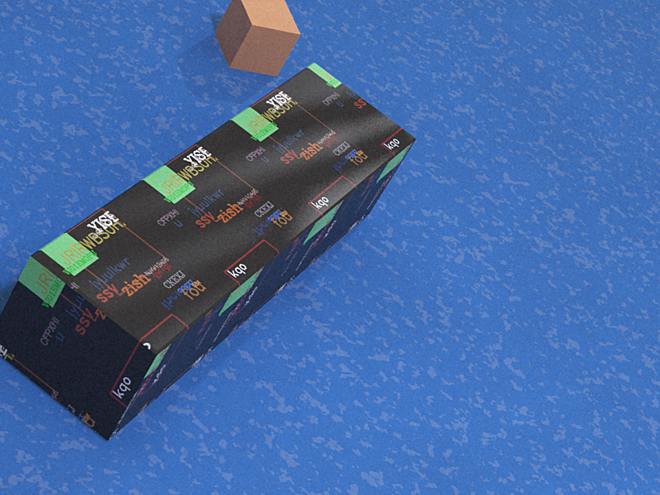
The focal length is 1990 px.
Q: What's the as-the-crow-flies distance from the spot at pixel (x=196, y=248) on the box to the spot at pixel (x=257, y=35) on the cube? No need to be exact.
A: 0.18 m
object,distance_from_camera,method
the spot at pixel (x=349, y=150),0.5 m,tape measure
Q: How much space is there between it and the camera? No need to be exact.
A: 0.5 m
